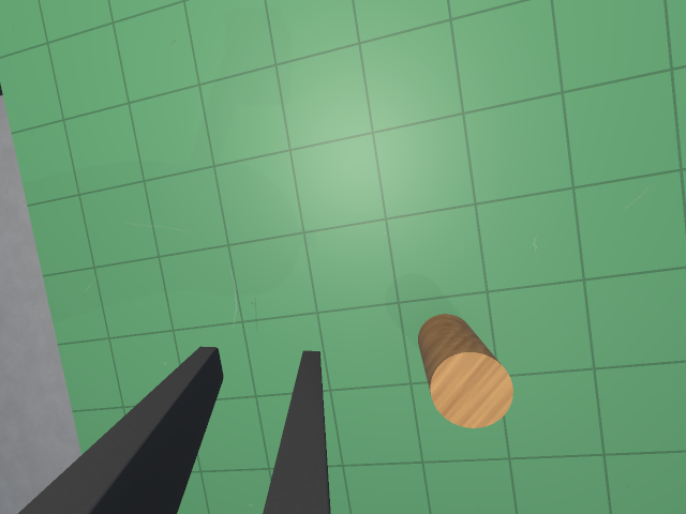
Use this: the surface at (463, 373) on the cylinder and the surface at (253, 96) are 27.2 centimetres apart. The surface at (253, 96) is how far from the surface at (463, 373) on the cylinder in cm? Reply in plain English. Based on your figure, 27.2 centimetres.
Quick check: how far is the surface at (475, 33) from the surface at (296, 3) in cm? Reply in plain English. 14.9 centimetres
